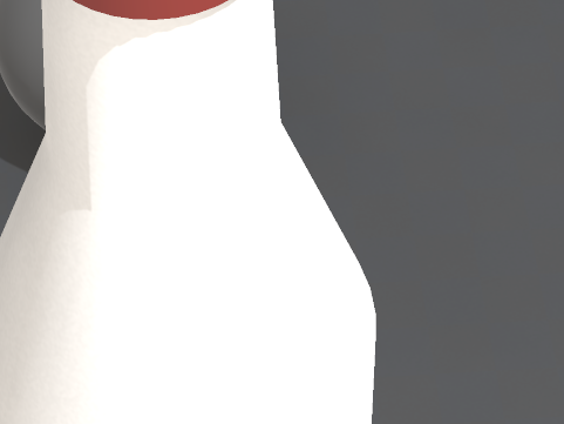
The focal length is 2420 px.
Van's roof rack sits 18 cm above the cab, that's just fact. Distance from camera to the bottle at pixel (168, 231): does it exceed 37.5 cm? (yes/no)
no
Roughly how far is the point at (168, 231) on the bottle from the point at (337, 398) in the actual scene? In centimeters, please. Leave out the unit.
4.2
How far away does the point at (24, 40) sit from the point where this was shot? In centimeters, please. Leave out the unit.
53.5
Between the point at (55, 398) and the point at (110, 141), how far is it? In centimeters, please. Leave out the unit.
4.6
